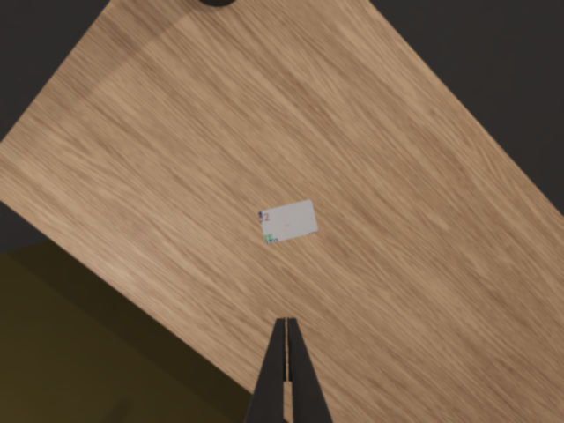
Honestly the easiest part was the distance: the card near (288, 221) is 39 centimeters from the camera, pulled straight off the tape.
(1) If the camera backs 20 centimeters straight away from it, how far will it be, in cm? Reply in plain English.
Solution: That would be 59 centimeters.
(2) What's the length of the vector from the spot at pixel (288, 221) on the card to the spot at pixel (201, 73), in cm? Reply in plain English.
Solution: It comes to 24.9 centimeters.
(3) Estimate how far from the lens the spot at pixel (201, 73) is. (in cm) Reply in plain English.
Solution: The depth is 35.6 centimeters.
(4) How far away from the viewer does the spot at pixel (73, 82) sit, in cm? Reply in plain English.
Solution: 35.2 centimeters from the camera.
